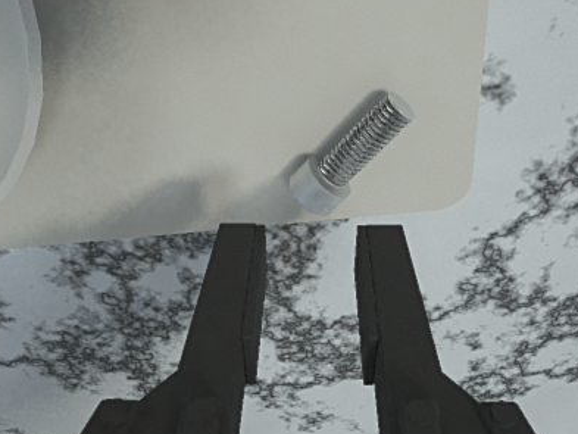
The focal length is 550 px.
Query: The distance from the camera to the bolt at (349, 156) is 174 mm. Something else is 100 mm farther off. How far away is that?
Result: 274 mm
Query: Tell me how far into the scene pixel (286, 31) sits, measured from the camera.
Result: 160 mm
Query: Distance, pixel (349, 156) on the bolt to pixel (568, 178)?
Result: 87 mm
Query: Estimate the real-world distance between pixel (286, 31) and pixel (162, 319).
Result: 147 mm
